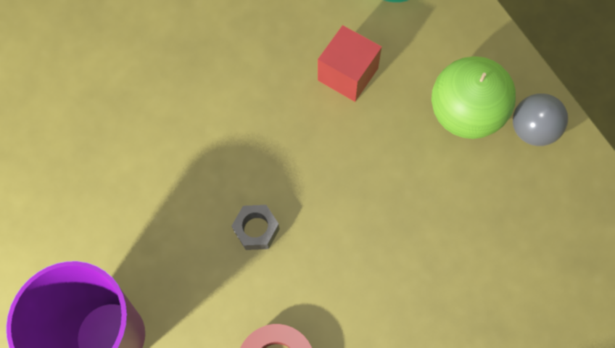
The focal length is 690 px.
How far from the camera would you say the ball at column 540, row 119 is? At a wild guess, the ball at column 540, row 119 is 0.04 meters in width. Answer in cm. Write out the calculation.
Real size ≈ 4.2 cm
Endpoints: (513, 119), (568, 119)
Size in pixels = 568 - 513 = 55 px
Depth = focal length · real size / size in pixels = 690 · 4.2 / 55 = 52.7 cm
